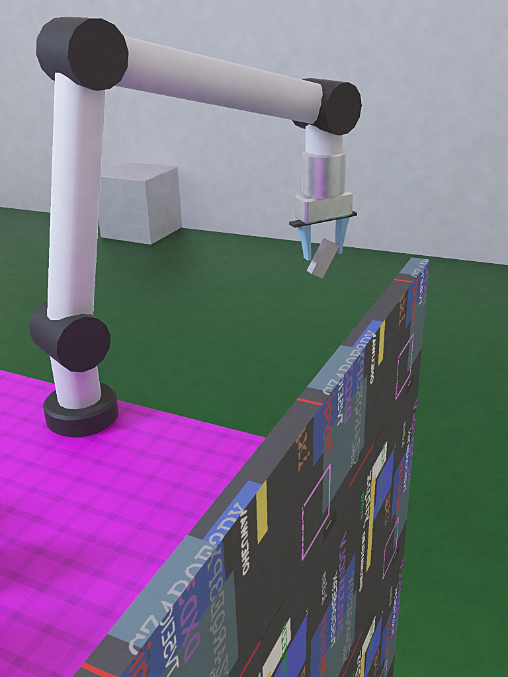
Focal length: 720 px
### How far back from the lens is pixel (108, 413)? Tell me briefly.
39.9 inches from the camera.

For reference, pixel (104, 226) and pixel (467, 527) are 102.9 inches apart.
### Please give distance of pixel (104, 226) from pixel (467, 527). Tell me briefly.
The stated value is 102.9 inches.

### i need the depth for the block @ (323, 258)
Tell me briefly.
That's 49.3 inches.

